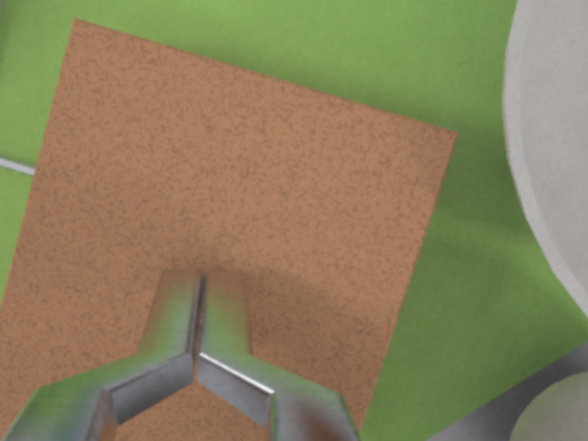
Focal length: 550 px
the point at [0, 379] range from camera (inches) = 5.5
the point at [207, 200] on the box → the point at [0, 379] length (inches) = 2.9
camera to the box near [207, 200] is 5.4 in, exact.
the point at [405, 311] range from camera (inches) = 6.9
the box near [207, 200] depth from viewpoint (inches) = 5.4
